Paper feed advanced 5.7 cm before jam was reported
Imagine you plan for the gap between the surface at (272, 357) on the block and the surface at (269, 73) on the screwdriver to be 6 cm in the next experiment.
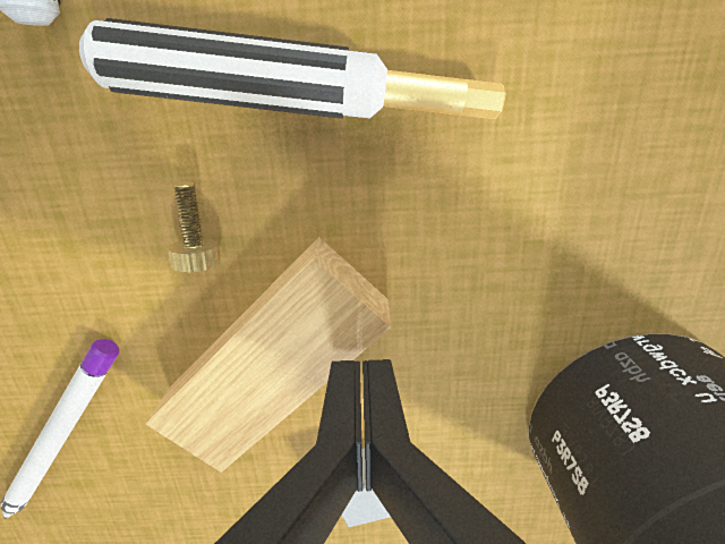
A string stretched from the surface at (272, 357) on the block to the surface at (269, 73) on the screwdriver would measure 8 cm.
